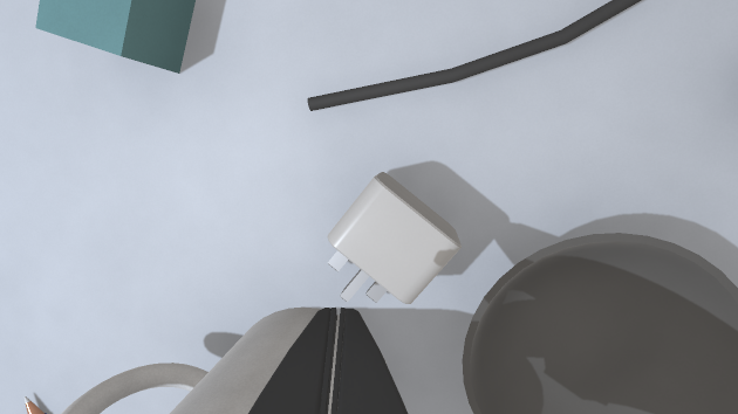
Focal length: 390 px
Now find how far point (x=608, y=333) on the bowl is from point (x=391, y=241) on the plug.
10.8 centimetres
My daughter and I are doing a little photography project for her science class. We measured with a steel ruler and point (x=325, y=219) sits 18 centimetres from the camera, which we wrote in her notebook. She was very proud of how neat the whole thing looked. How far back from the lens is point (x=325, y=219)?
18 centimetres
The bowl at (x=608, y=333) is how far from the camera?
16.7 centimetres
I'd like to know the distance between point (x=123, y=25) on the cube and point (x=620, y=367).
23.9 centimetres
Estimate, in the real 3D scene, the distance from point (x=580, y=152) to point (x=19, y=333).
29.4 centimetres
